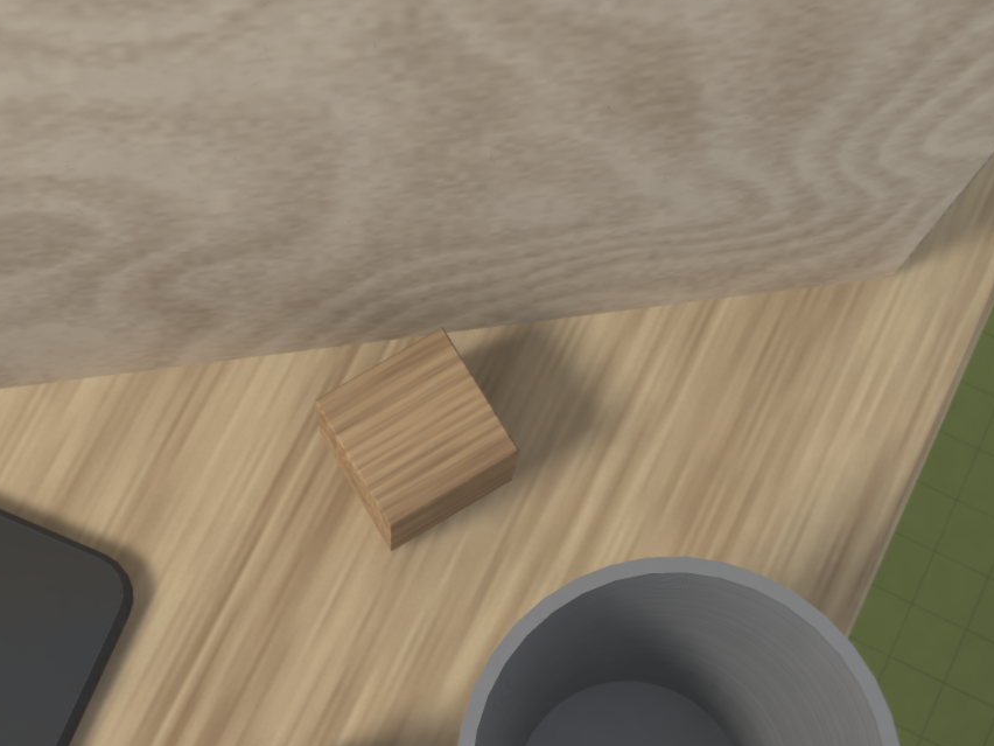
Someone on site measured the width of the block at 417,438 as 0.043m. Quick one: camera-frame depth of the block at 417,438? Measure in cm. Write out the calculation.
Physical size ≈ 4.3 cm (as stated)
Edge pixels: (348, 478), (486, 397)
Size in pixels = sqrt((486 - 348)^2 + (478 - 397)^2) = 160 px
Focal length ≈ 1990 px
Depth = focal length * physical size / size in pixels = 1990 * 4.3 / 160 = 53.5 cm
